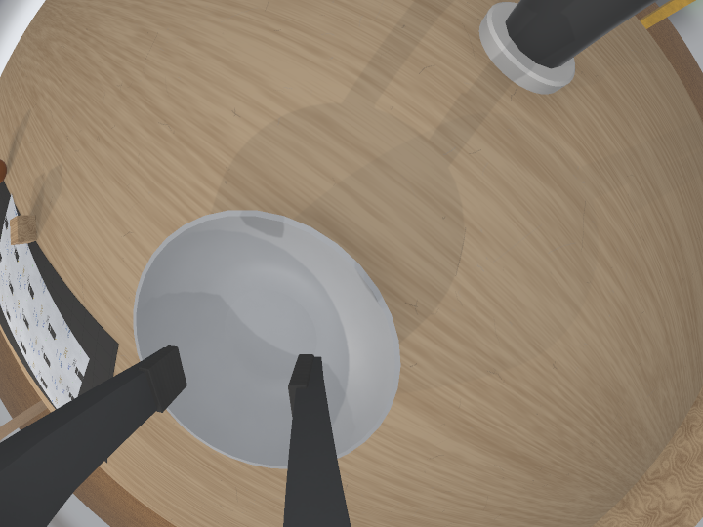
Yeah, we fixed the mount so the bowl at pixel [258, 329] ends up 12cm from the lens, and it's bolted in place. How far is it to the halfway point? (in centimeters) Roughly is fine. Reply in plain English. That comes to 6cm.
